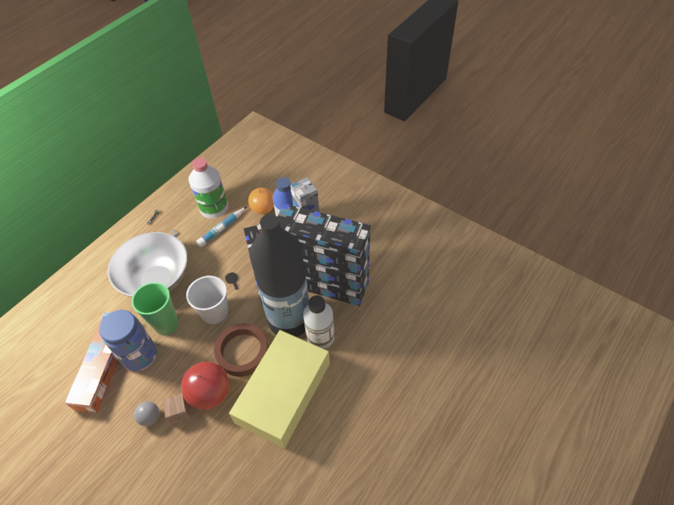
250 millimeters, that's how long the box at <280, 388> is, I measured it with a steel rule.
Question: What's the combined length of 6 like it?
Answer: 1500 millimeters

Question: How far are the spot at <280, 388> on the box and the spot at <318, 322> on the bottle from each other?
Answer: roughly 184 millimeters

